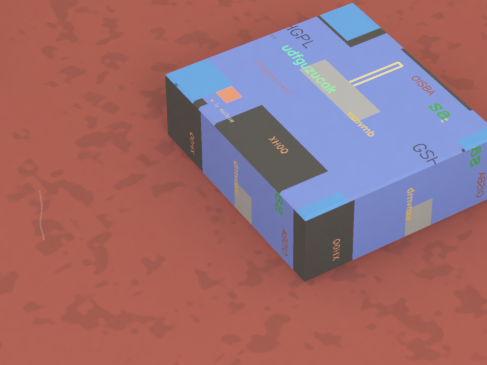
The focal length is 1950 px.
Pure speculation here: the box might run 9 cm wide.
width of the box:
8 cm.
